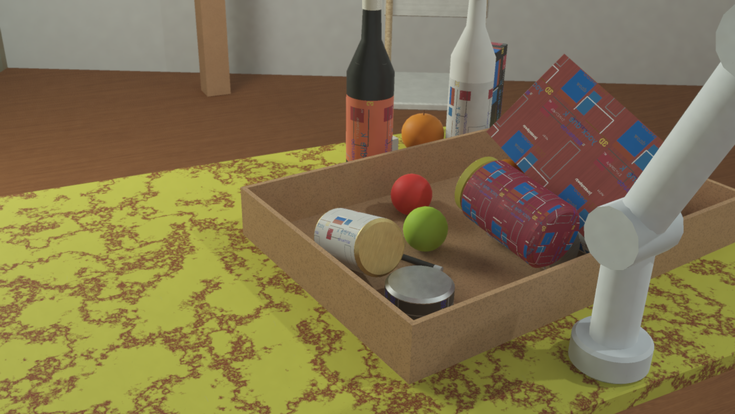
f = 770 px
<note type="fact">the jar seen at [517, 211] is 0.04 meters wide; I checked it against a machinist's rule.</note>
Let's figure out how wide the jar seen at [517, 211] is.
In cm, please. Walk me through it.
Actual size ≈ 4.0 cm (from the question)
So the width is 4.0 cm.
